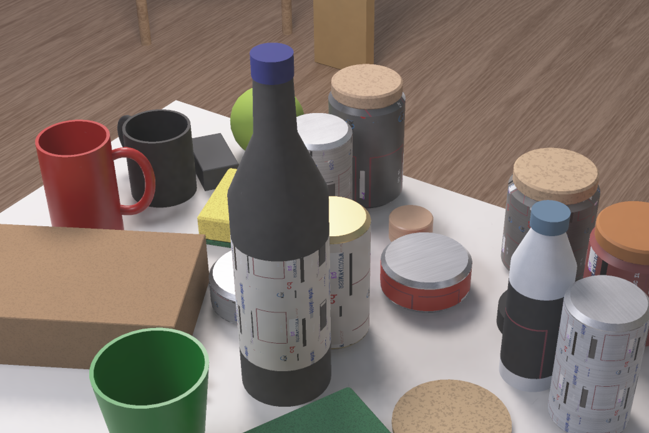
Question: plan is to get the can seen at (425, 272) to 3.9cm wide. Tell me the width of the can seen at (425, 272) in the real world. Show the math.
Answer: Distance ≈ 98.5 cm
Edge pixels: (380, 272), (471, 272)
Size in the image = 471 - 380 = 91 px
Focal length ≈ 1080 px
Actual size = distance * size in the image / focal length = 98.5 * 91 / 1080 = 8.3 cm
